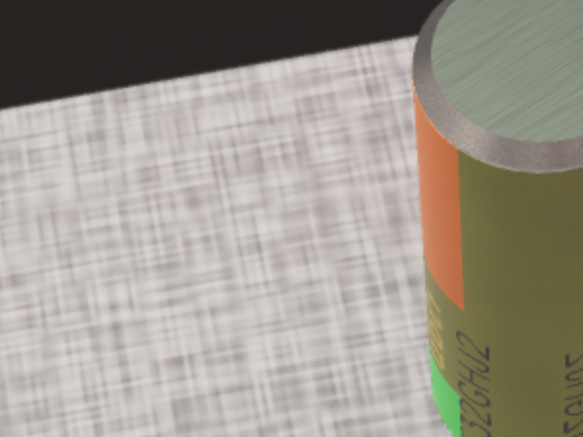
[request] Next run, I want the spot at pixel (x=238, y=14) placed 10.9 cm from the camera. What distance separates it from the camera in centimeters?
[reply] 115.9
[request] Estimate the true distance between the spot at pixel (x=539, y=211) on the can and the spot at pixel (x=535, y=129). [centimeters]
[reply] 2
